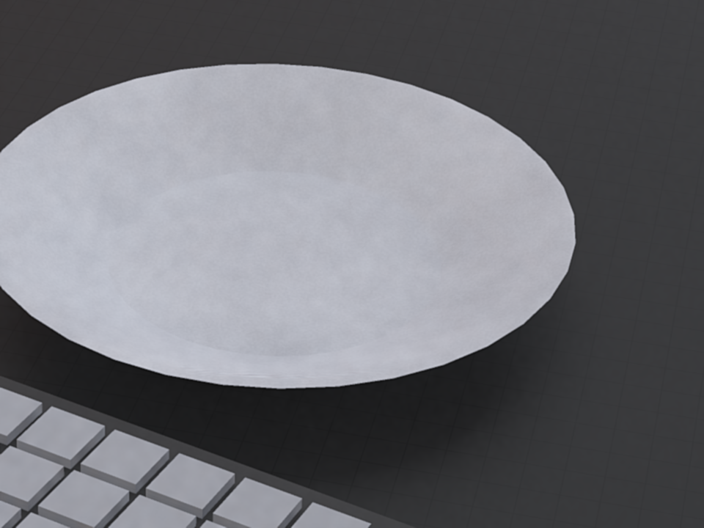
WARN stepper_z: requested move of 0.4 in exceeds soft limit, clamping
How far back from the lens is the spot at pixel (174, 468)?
roughly 23.1 in
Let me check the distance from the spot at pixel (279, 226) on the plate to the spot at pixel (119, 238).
roughly 1.9 in
